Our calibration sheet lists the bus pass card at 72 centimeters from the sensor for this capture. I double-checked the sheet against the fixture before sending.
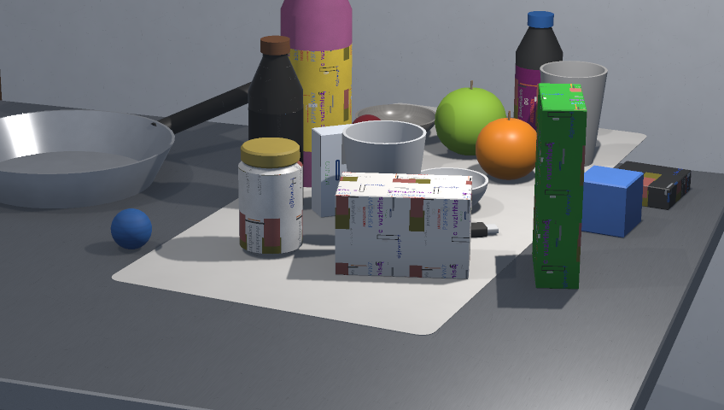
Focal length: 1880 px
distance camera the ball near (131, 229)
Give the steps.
True span ≈ 3.8 cm
Opposite edges: (111, 228), (151, 228)
Span in the image = 151 − 111 = 40 px
Depth = focal length × true span / span in the image = 1880 × 3.8 / 40 = 178.6 cm
